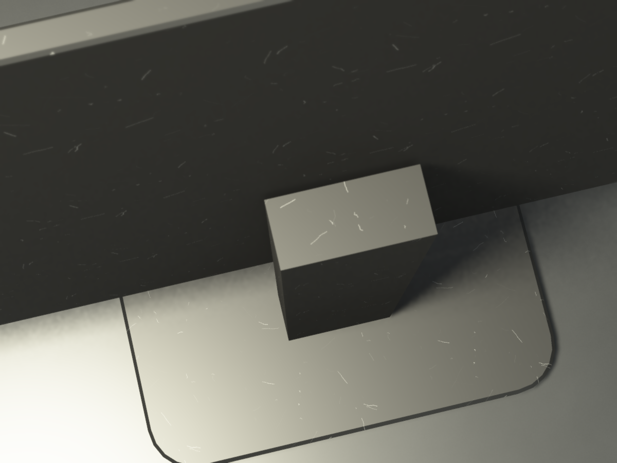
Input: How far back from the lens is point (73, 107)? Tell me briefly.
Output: 0.328m.
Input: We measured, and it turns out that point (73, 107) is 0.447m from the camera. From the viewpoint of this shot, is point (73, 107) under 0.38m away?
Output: no
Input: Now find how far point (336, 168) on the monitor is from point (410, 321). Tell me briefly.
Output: 0.398m
